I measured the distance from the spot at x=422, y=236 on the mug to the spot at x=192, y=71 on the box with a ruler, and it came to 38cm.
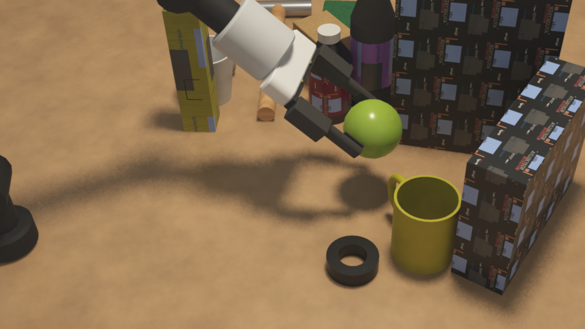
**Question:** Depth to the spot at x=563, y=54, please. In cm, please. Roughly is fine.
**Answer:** 115cm.

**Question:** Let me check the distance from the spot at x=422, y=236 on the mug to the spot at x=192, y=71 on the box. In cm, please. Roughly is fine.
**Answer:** 38cm.

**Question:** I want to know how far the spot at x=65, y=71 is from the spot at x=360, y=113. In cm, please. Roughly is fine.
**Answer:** 55cm.

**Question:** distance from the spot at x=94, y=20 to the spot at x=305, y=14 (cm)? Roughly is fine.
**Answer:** 36cm.

